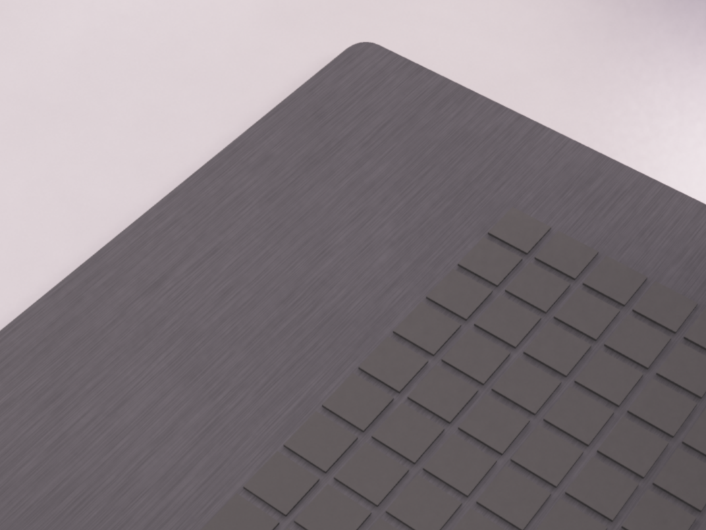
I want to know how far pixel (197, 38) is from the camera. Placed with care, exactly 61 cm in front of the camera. No need to estimate: it's 61 cm.
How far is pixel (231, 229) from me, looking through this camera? The camera is 51.3 cm from pixel (231, 229).
